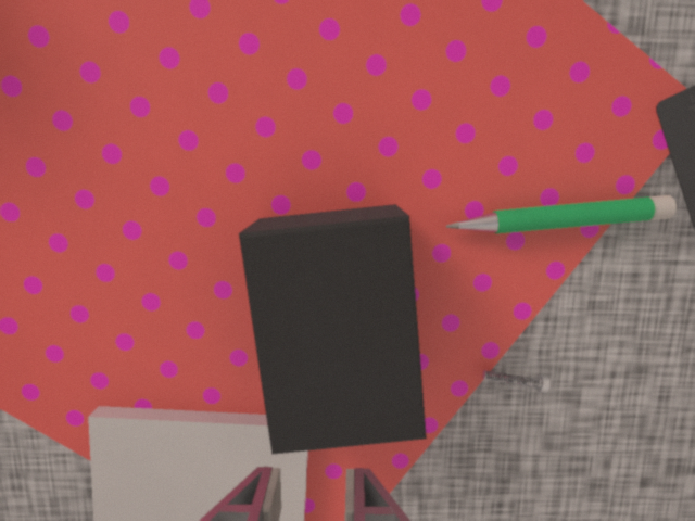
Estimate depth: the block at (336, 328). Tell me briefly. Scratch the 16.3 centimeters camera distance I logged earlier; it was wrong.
Around 16.4 centimeters.

